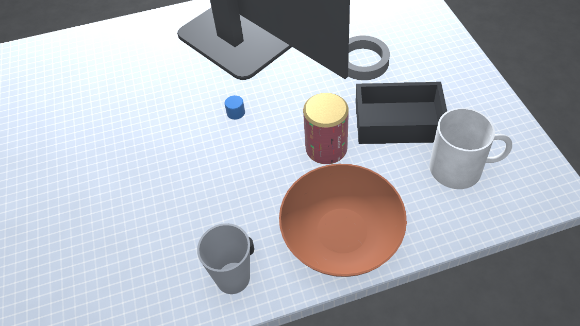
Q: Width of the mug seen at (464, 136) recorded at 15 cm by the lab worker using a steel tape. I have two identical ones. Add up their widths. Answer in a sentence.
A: Going by the figure you gave, it's 30 cm.
